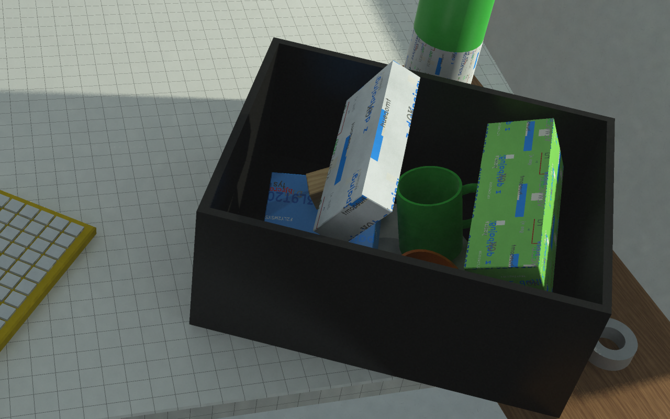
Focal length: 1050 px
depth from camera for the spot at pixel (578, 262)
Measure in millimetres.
1147

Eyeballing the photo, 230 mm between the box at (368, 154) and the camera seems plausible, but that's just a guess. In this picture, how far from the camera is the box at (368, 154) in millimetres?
1017

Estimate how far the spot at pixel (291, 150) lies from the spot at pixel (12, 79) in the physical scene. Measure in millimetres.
379

